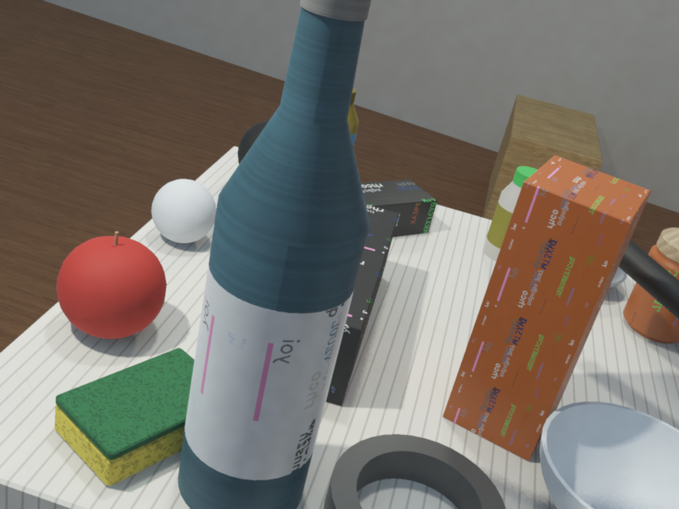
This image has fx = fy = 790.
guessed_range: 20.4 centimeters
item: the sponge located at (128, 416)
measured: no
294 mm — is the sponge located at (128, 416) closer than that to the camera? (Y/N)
N.
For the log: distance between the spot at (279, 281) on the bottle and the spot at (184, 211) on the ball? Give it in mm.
Approx. 330 mm.
